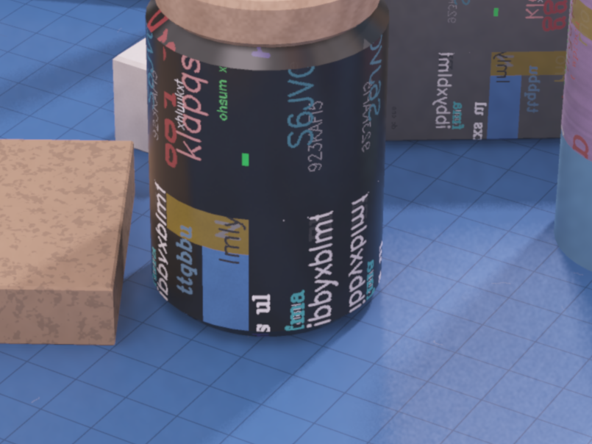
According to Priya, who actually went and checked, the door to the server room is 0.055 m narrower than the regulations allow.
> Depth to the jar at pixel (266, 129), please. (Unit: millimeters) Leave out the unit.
743
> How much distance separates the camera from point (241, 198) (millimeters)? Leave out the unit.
756
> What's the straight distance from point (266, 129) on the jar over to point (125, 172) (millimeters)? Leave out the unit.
103
